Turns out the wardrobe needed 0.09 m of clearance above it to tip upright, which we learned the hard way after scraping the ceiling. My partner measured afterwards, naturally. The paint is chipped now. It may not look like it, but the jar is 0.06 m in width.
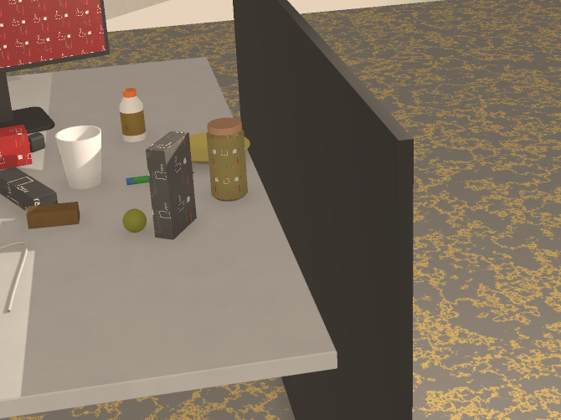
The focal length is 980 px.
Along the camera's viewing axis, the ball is 1.54 m out.
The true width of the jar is 0.06 m.
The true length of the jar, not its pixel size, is 0.14 m.
